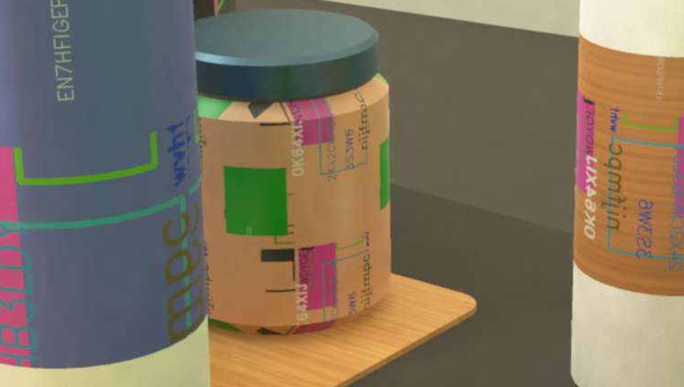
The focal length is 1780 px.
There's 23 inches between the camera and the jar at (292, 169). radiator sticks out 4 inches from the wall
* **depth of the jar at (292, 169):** 23 inches
